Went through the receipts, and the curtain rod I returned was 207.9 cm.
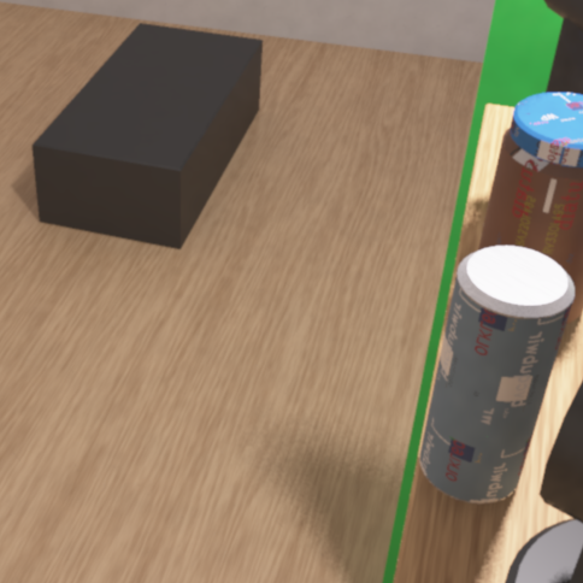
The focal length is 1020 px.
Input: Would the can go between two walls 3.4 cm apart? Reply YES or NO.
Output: NO
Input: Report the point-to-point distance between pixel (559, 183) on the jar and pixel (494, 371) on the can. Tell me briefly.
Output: 15.6 cm or so.
